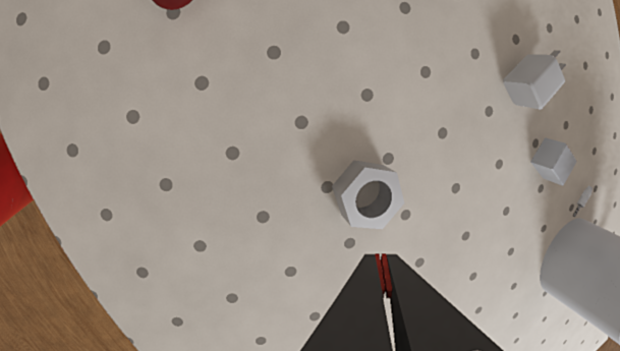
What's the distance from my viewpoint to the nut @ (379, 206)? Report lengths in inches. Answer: 9.4
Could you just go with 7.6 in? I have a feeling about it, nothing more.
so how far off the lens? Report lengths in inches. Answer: 9.4
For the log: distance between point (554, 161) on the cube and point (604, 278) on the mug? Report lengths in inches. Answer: 4.8
